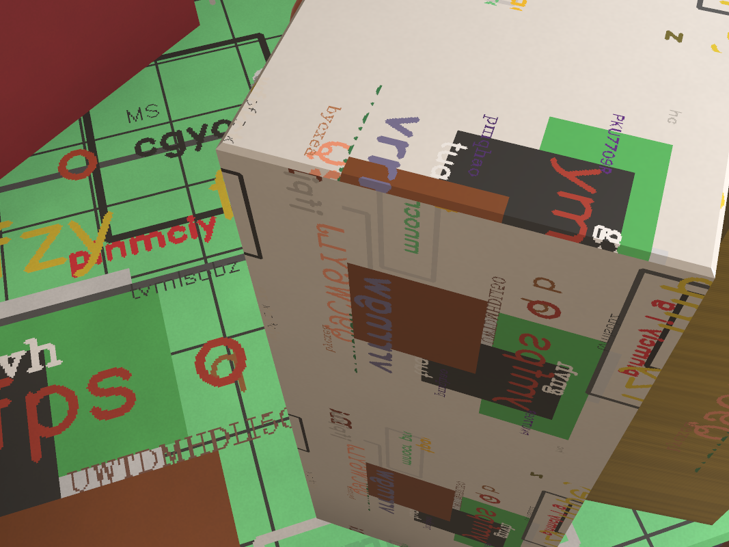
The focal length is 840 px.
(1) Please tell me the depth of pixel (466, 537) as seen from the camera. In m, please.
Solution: The camera is 0.22 metres from pixel (466, 537).
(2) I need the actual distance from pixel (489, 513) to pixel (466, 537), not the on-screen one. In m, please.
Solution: ~0.025 metres
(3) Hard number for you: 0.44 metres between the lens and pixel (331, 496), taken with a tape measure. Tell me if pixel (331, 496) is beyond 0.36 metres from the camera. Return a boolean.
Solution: true
